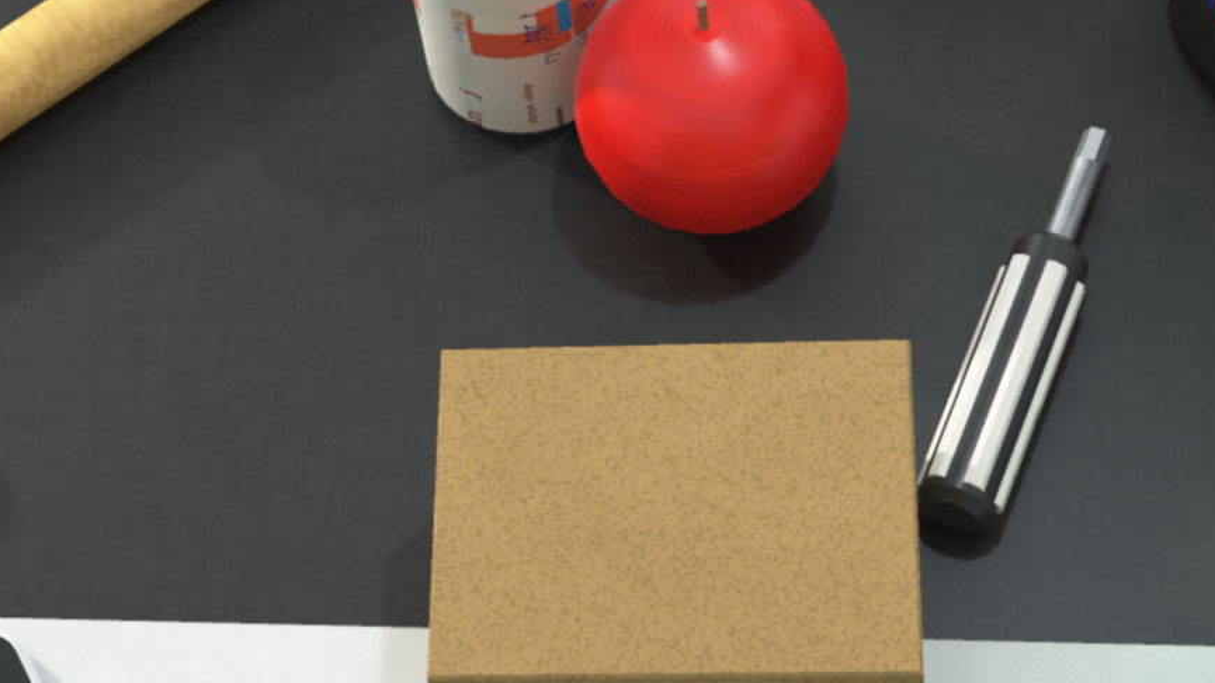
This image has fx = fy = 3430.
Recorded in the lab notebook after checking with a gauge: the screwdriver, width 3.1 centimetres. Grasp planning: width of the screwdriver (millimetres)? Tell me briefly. 31 millimetres
